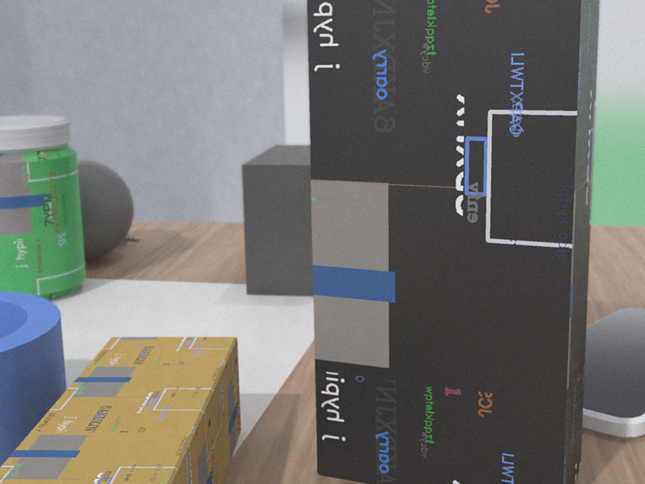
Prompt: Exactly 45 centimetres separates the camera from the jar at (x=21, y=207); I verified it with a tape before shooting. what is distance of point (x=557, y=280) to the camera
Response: Depth: 24.2 centimetres.

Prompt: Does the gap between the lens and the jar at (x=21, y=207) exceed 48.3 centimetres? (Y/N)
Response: N.

